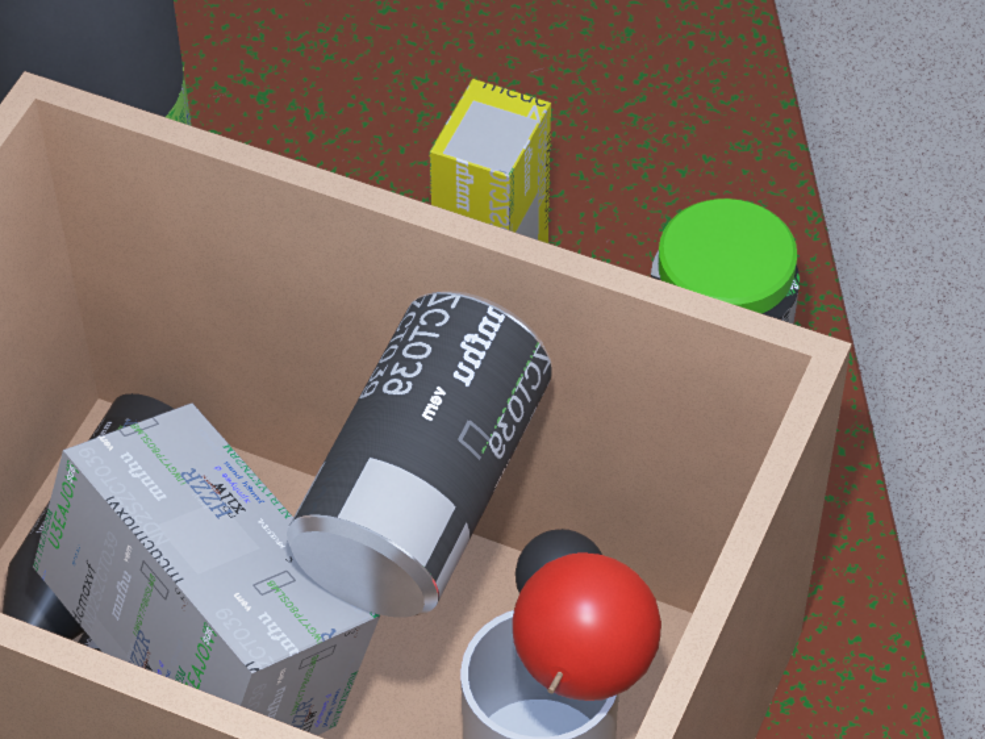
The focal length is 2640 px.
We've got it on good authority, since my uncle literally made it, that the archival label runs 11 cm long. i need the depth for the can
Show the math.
True span ≈ 13.4 cm
Opposite edges: (343, 600), (500, 306)
Apparent span = √((500 - 343)² + (600 - 306)²) = 333 px
Depth = focal length × true span / apparent span = 2640 × 13.4 / 333 = 106.2 cm
